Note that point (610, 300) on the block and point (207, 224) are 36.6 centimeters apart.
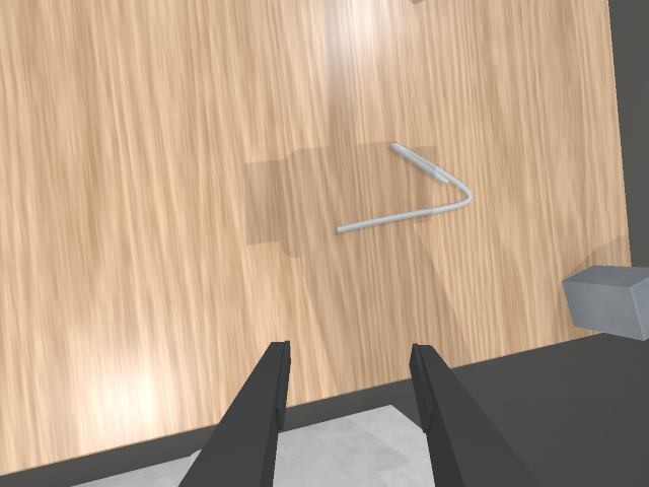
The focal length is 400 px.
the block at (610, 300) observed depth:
36.7 centimeters
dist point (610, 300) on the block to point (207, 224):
36.6 centimeters
